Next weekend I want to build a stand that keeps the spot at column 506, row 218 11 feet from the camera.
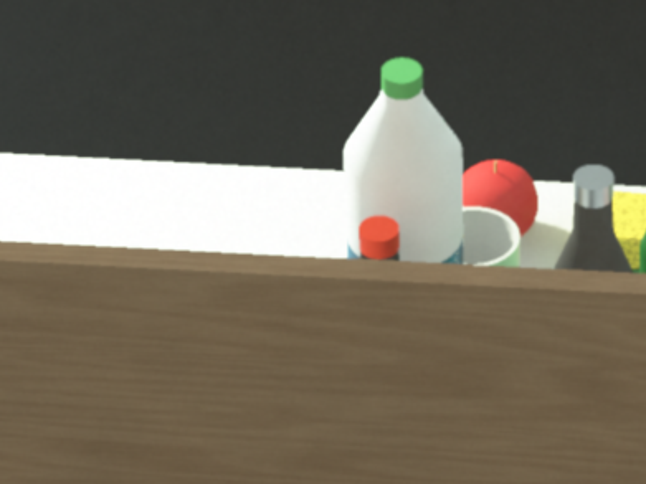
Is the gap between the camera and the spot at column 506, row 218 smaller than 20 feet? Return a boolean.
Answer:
true
